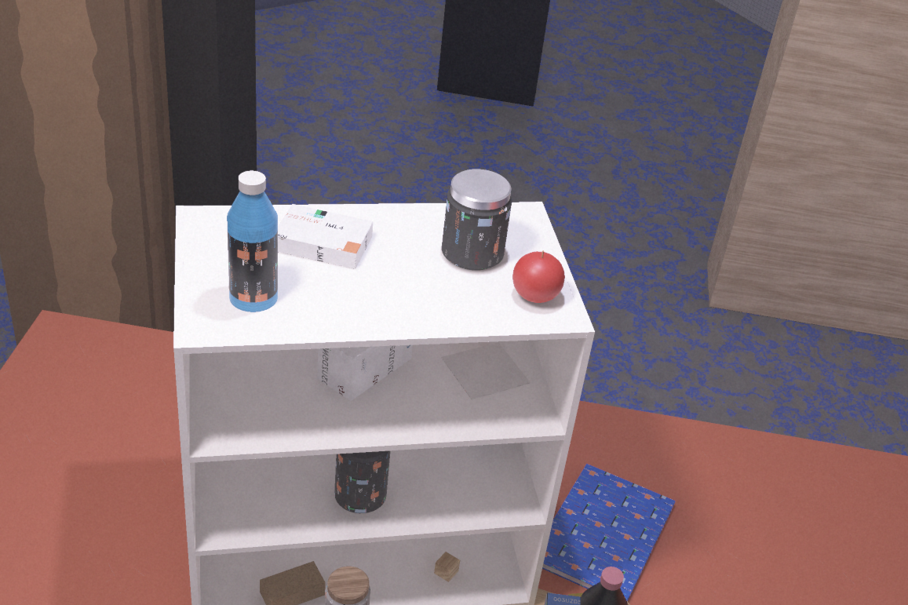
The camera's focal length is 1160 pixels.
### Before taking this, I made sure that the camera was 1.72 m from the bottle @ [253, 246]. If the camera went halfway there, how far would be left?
0.86 m.

